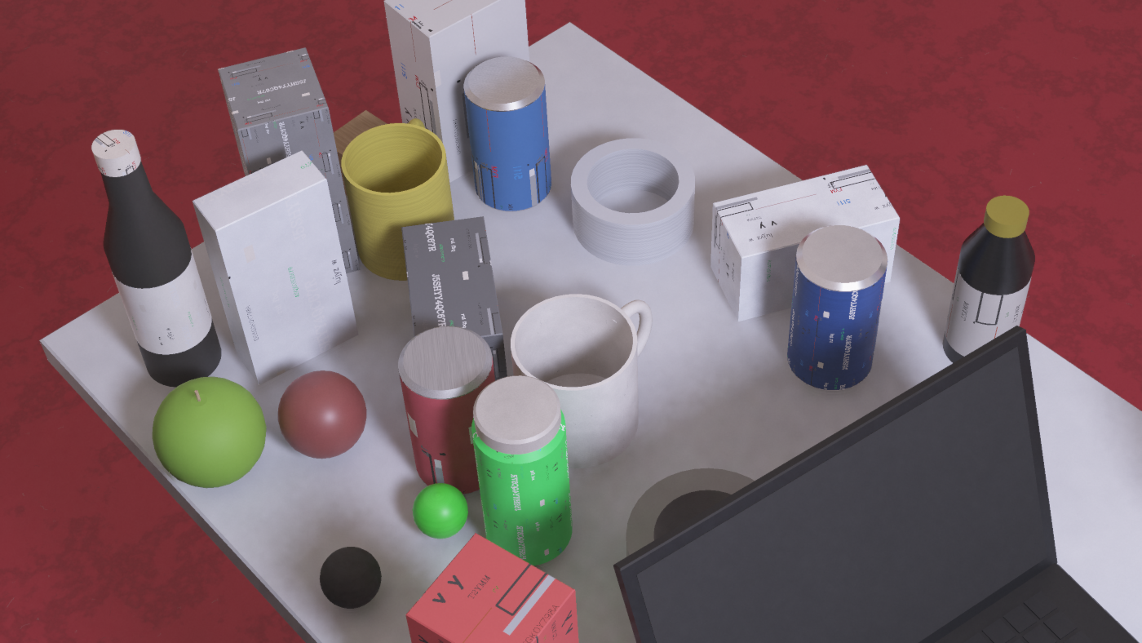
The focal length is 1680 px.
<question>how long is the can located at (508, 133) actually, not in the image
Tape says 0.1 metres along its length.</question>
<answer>0.1 metres</answer>
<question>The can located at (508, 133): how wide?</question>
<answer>0.05 metres</answer>
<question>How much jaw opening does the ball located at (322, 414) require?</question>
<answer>0.05 metres</answer>
